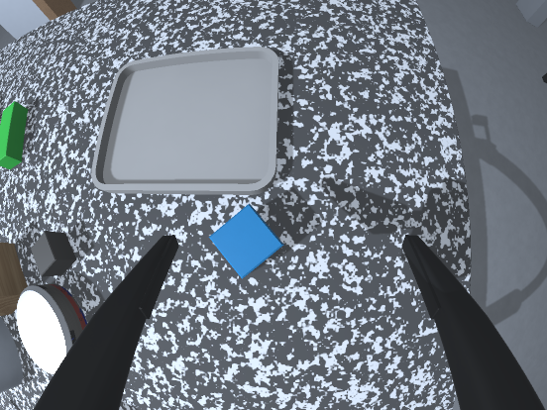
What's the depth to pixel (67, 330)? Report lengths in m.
Around 0.154 m.
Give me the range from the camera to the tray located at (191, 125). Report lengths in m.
That's 0.203 m.
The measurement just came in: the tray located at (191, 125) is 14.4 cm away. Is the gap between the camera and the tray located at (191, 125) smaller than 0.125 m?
No.
